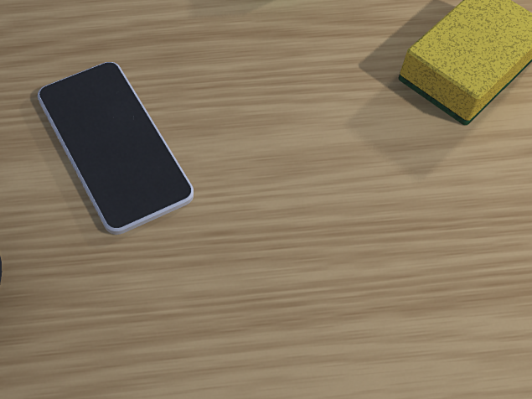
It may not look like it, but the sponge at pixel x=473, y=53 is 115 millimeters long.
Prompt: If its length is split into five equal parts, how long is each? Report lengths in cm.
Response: 2.3cm

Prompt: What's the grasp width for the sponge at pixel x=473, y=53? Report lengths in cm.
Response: 7.7cm

